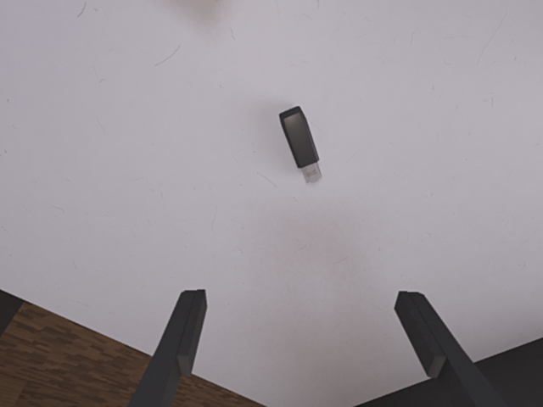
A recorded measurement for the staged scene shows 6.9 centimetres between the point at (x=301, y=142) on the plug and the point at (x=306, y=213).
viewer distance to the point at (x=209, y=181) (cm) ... 20.5
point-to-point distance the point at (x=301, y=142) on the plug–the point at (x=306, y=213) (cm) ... 6.9
